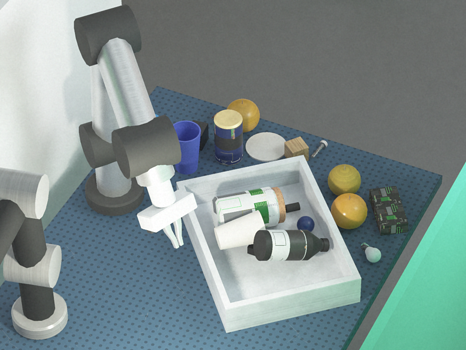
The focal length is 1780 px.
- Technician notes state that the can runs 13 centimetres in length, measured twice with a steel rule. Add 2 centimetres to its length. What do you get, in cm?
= 15
